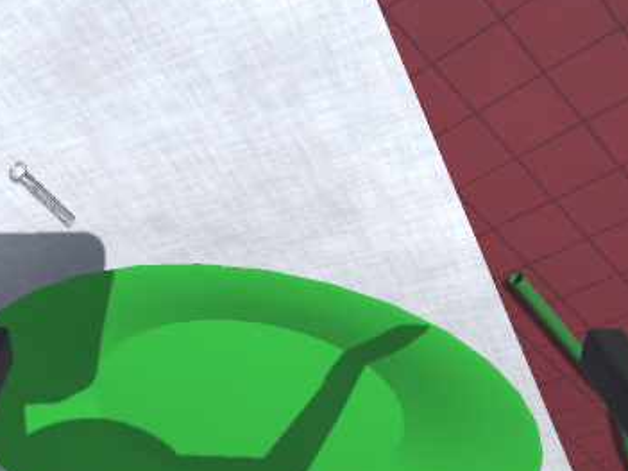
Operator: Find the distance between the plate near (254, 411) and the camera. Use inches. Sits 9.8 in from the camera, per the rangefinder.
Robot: 9.8 in
